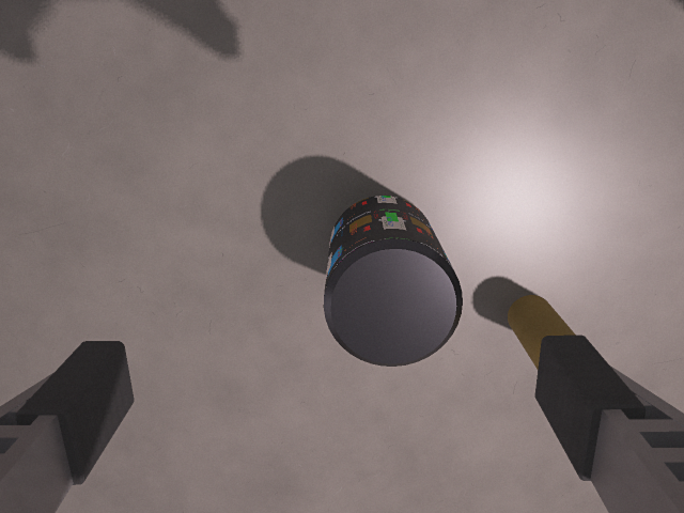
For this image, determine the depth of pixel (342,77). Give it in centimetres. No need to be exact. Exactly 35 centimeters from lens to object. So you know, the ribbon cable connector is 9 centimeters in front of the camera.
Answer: It's 35 centimeters away.
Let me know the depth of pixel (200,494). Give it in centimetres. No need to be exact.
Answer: 46 centimeters from the camera.
